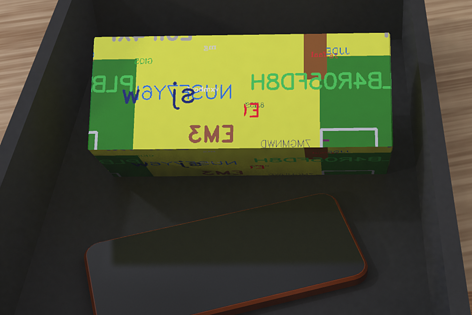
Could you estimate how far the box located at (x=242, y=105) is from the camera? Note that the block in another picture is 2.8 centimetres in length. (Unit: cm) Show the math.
Real size ≈ 18.3 cm
Opposite edges: (90, 107), (391, 103)
Size in the image = sqrt((391 - 90)^2 + (107 - 103)^2) = 301 px
Focal length ≈ 1000 px
Distance from the camera = focal length * real size / size in the image = 1000 * 18.3 / 301 = 60.8 cm
